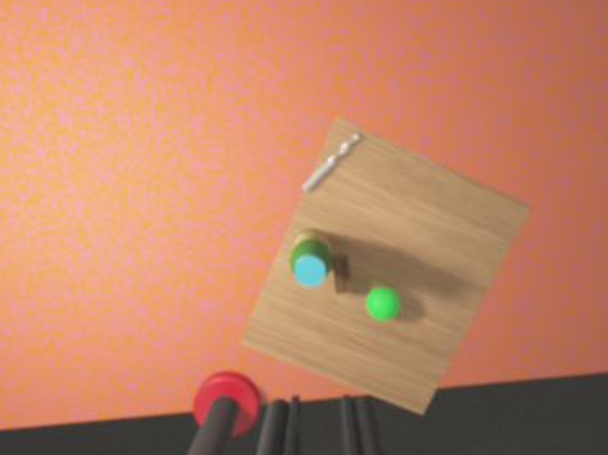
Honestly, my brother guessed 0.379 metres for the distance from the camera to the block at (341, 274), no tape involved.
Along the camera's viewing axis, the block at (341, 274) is 0.474 metres out.
